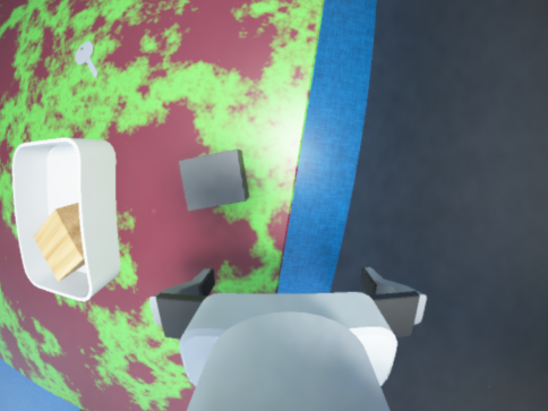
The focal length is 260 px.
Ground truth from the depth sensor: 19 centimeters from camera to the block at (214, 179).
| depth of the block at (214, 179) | 19 centimeters |
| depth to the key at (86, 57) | 19 centimeters |
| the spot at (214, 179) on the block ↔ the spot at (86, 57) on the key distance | 20 centimeters |
